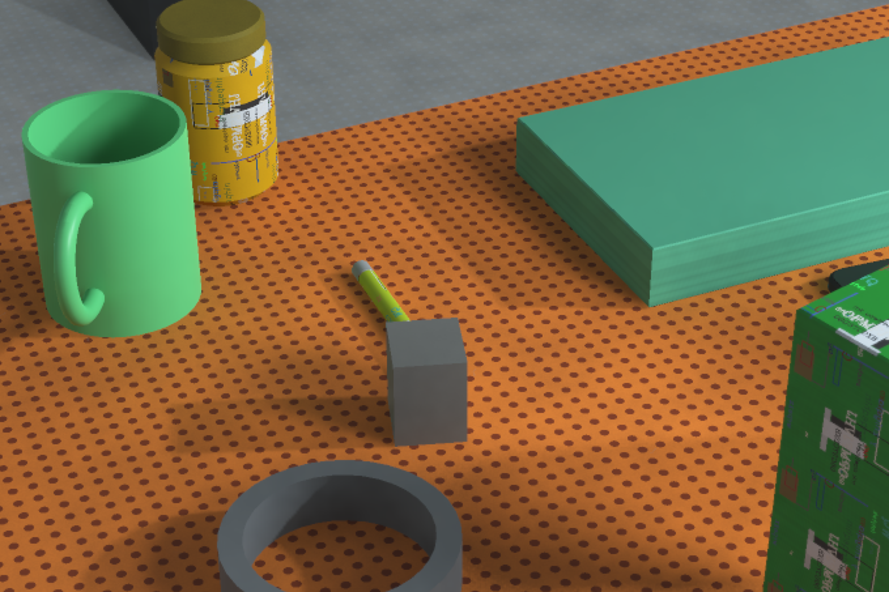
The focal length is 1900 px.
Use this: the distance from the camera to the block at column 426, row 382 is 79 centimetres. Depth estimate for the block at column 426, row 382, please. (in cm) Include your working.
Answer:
Depth = 79.0 cm (your figure)
So the depth is 79.0 cm.
